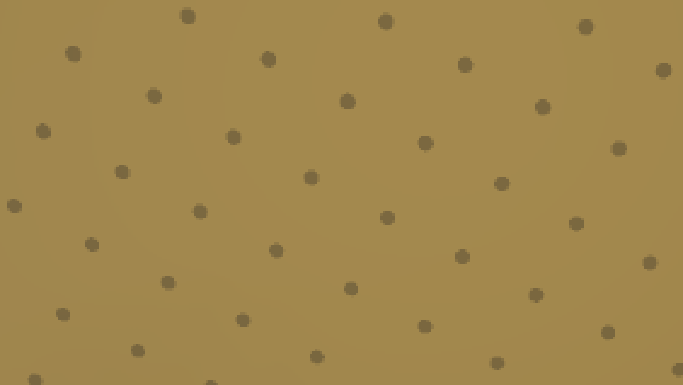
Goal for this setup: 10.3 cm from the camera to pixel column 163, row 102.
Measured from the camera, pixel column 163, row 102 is 13.7 cm away.
